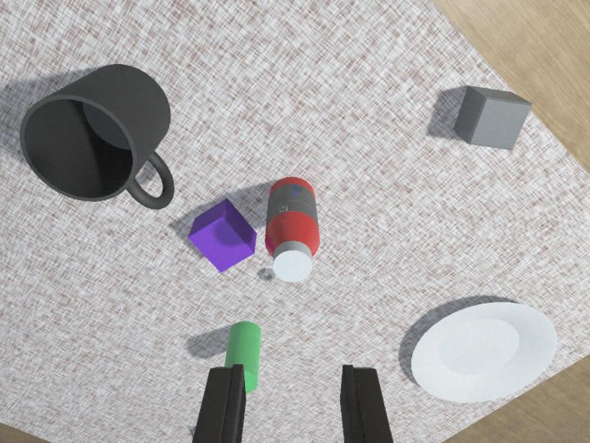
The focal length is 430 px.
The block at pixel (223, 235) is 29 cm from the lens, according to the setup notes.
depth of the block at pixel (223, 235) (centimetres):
29
